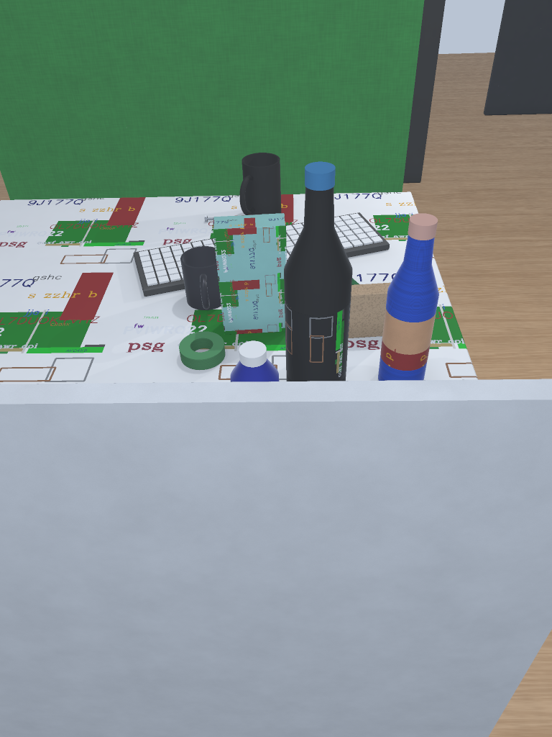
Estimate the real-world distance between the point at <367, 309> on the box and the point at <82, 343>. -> 418 millimeters
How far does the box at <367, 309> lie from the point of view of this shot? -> 827 millimeters
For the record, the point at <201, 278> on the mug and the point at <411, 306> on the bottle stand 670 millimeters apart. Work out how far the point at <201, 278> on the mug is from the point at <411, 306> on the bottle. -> 670 millimeters
